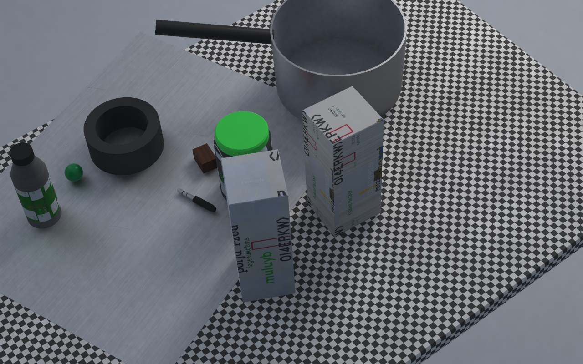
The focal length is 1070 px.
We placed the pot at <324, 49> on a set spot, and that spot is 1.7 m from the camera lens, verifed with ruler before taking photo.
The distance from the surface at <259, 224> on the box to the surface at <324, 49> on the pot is 0.5 m.
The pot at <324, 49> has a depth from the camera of 1.7 m.
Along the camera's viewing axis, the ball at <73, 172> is 1.54 m out.
